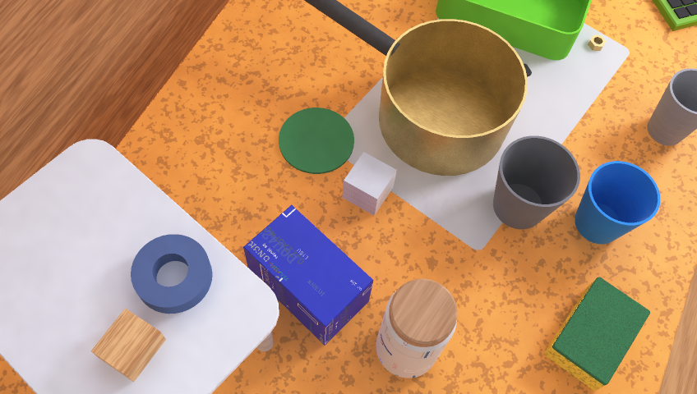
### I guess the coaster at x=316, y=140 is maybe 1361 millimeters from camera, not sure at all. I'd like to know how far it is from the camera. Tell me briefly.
That's 885 millimeters.

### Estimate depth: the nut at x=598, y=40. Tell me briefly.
Around 976 millimeters.

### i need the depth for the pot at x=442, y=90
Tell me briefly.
928 millimeters from the camera.

